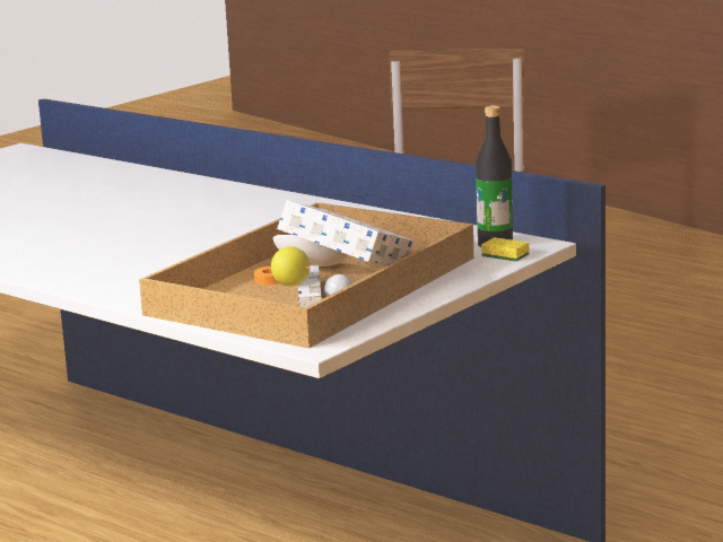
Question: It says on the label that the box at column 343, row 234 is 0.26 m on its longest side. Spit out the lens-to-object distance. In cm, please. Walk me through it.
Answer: Physical span ≈ 26.0 cm (given)
Edges: (283, 213), (405, 255)
Span in pixels = √((405 − 283)² + (255 − 213)²) = 129 px
Focal length ≈ 1680 px
Distance = focal length × physical span / span in pixels = 1680 × 26.0 / 129 = 338.6 cm
